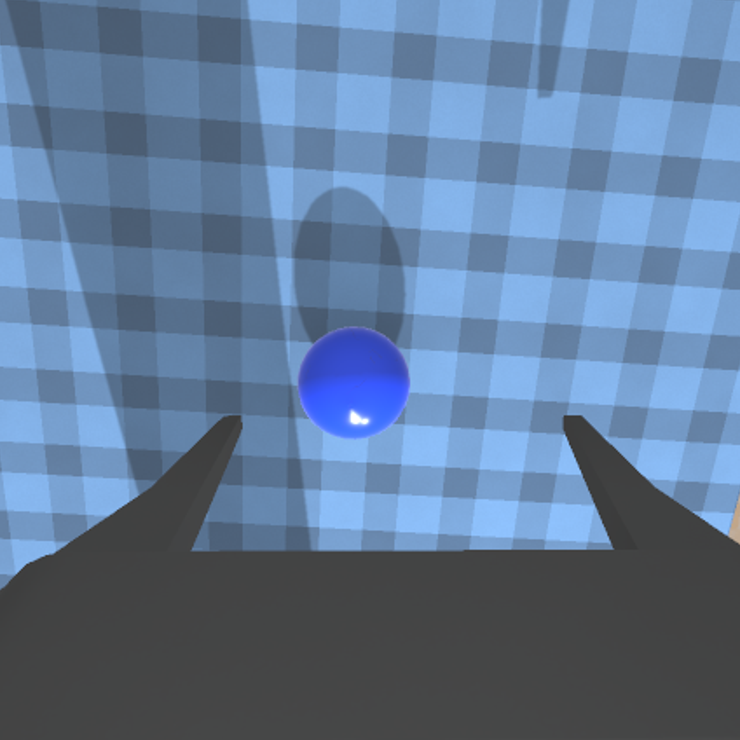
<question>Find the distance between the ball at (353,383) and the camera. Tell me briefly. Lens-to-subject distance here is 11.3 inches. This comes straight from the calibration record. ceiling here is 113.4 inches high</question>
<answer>Depth: 11.3 inches.</answer>
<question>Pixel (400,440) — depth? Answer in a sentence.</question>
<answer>It's 14 inches away.</answer>
